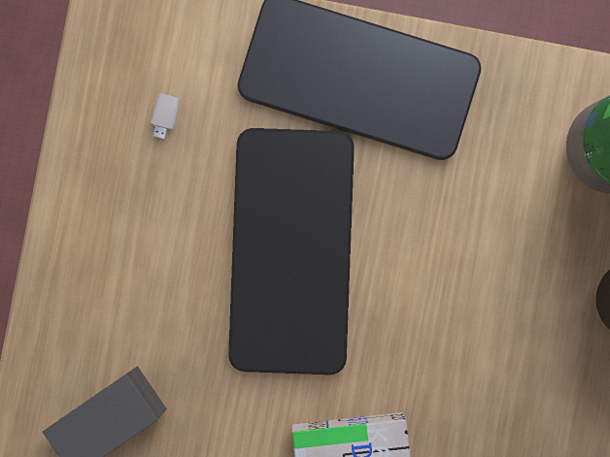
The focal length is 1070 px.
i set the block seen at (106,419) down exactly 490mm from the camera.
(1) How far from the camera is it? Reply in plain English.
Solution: The camera is 490mm from the block seen at (106,419).
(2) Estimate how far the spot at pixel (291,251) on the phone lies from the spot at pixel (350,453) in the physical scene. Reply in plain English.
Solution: Straight line: 100mm.
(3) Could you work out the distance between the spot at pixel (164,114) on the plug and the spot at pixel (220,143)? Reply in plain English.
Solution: I get 31mm.
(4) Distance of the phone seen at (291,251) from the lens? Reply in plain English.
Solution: That's 518mm.
